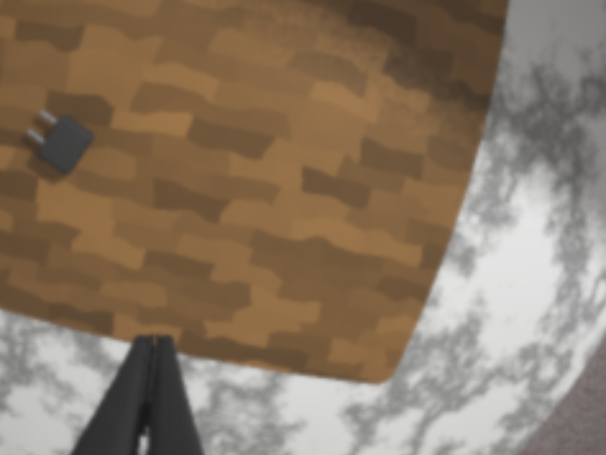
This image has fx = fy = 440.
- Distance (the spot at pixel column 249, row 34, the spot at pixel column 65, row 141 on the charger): 0.164 m
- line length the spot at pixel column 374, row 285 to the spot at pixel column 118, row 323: 0.232 m
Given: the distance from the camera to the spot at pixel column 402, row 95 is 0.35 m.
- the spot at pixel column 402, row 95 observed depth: 0.35 m
